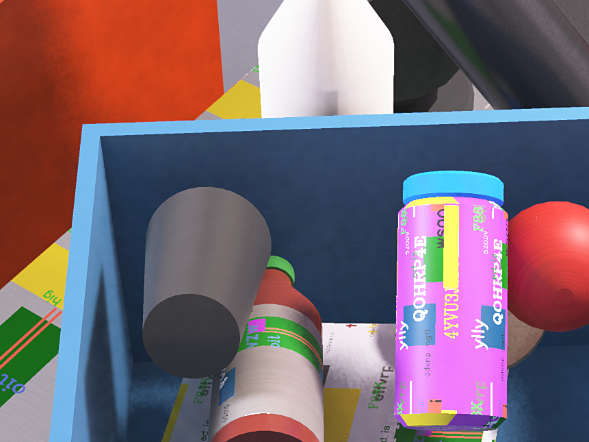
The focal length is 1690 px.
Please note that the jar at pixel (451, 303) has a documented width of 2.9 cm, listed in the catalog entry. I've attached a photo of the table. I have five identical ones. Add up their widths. 14.5 cm
